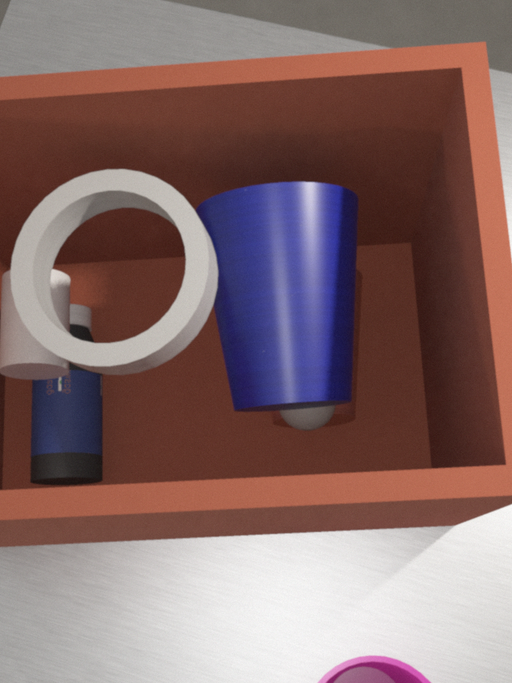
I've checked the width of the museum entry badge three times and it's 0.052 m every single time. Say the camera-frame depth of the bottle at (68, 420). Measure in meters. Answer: 0.55 m.
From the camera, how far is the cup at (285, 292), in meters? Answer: 0.433 m.
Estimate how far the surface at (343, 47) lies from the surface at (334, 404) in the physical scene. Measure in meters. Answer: 0.306 m.
